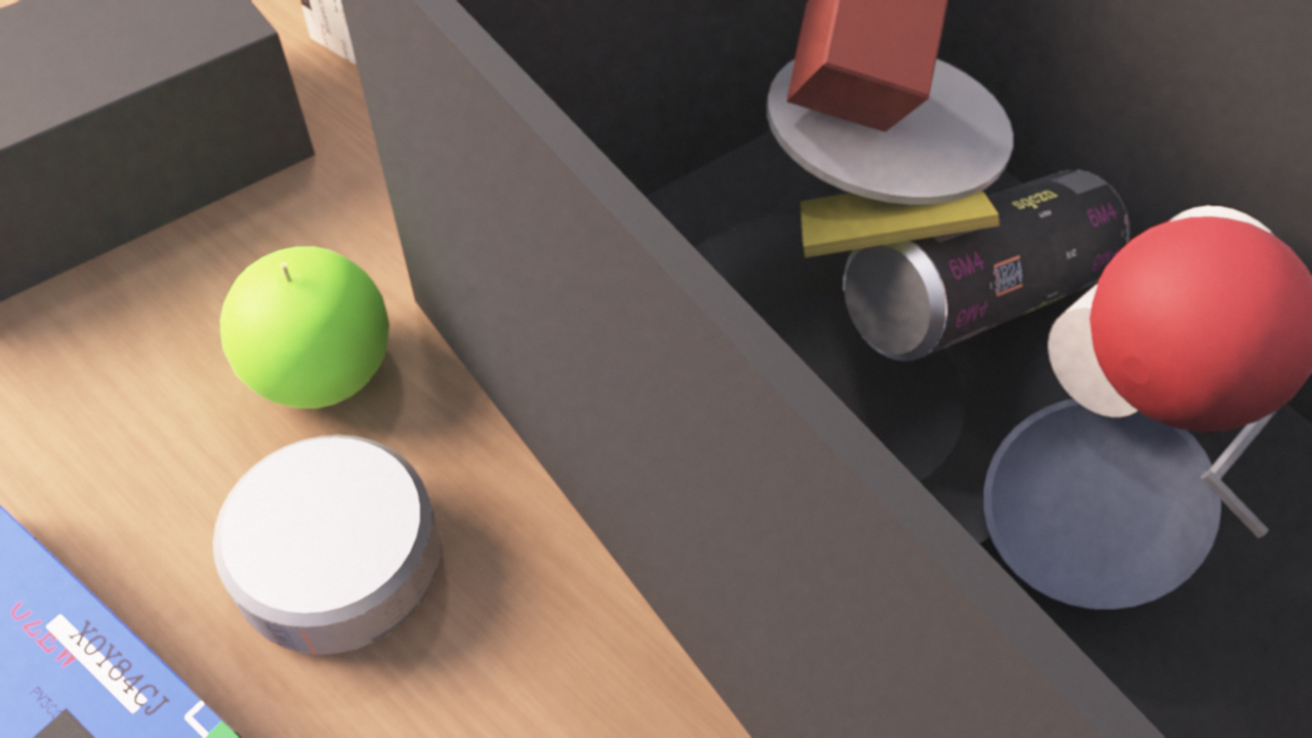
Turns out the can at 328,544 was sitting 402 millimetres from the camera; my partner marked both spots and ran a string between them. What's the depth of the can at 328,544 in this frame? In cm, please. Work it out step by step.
Depth ≈ 40.2 cm (as stated)
There's nothing to calculate: the depth is 40.2 cm.
